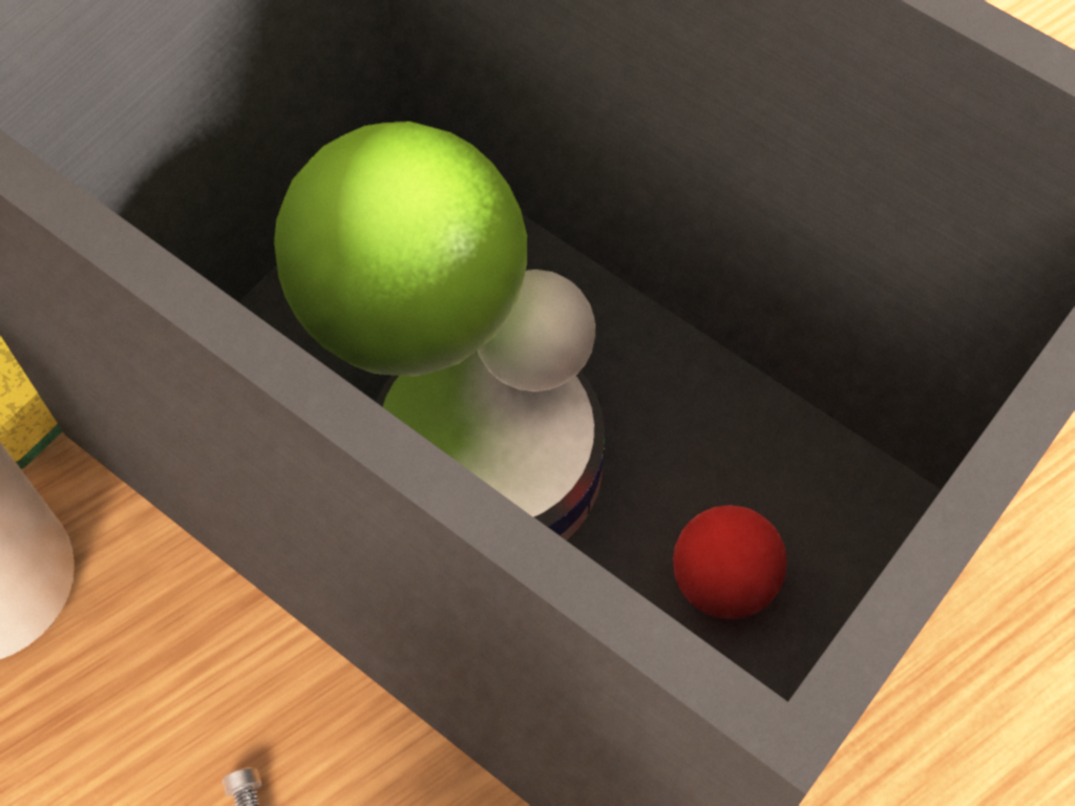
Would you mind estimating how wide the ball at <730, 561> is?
3.9 centimeters

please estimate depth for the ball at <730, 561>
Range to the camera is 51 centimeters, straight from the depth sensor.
51 centimeters

